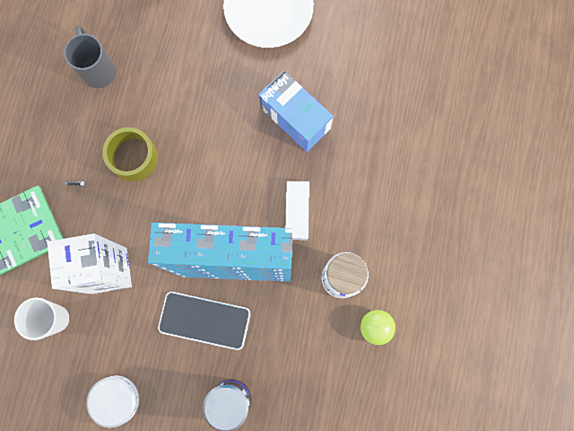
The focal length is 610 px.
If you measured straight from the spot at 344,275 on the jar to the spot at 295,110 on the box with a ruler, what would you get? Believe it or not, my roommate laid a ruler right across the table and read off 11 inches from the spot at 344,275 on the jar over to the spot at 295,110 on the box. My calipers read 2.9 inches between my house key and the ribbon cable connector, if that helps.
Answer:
That's given as 11 inches.
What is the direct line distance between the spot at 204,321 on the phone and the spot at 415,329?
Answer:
Straight line: 13.4 inches.
